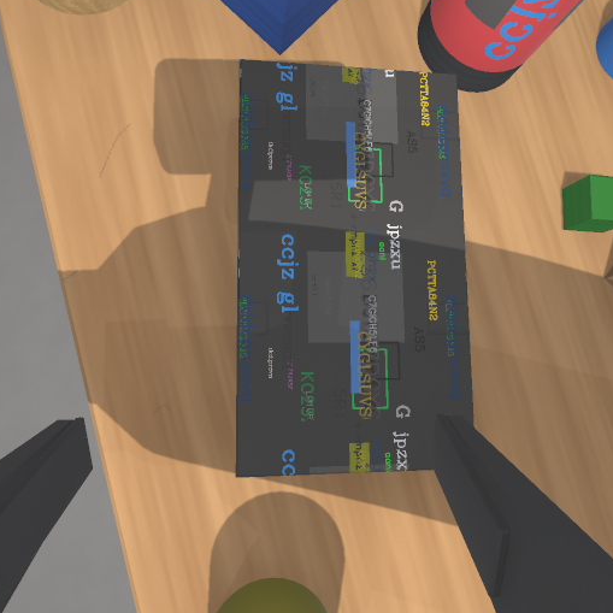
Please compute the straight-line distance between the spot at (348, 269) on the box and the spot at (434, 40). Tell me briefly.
11.4 cm
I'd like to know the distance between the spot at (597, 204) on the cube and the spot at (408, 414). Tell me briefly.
12.1 cm
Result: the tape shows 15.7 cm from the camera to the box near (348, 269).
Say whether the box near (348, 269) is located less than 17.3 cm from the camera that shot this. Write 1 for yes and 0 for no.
1
